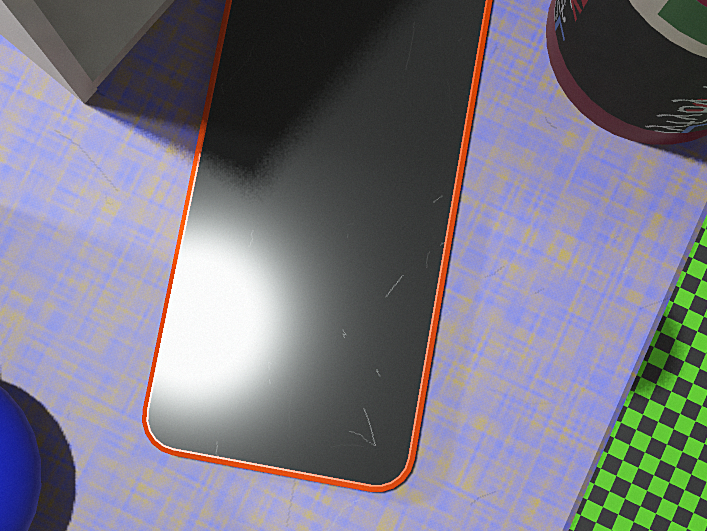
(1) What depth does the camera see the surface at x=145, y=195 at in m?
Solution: approximately 0.355 m
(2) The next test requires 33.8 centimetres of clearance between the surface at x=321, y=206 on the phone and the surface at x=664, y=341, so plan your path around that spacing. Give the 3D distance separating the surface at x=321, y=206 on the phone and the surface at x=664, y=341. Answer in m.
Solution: approximately 0.854 m
